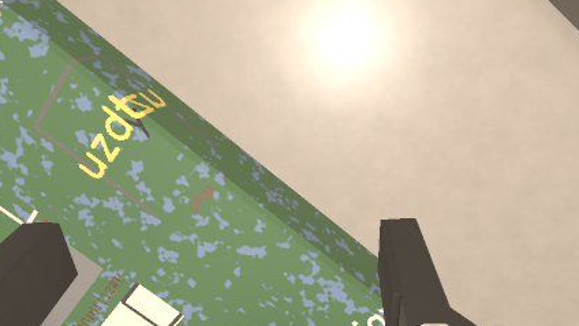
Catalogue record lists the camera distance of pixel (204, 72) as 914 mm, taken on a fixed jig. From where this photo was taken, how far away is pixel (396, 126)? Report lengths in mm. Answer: 862 mm
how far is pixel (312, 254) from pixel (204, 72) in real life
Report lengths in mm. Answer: 820 mm
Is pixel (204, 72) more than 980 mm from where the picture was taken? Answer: No
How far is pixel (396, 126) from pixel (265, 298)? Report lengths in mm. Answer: 754 mm
